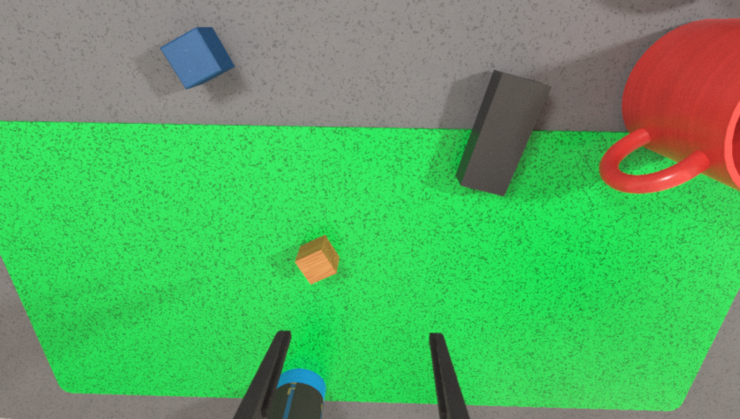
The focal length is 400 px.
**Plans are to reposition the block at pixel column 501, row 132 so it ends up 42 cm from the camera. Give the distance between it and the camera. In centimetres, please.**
23.7

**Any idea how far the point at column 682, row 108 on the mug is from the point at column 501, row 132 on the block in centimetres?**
8.7

